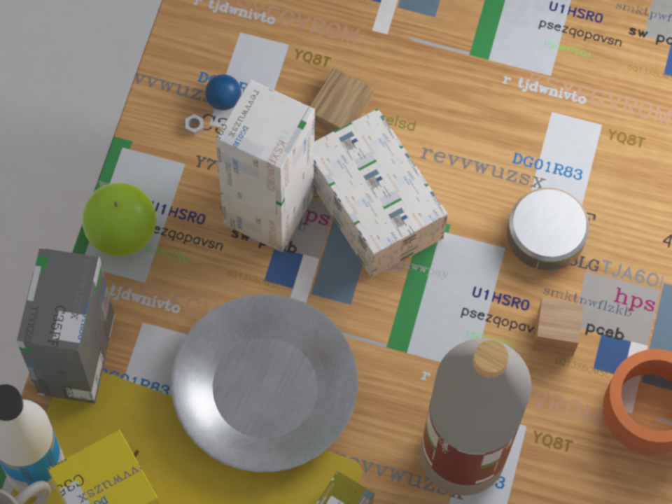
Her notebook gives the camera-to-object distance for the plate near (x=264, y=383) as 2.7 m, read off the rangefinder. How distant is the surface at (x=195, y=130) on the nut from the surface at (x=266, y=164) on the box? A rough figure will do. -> 0.3 m
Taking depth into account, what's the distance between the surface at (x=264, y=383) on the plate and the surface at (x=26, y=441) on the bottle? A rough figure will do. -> 0.4 m
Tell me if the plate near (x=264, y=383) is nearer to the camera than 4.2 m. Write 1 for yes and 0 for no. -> 1
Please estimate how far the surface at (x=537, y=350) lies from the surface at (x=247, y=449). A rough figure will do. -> 0.4 m
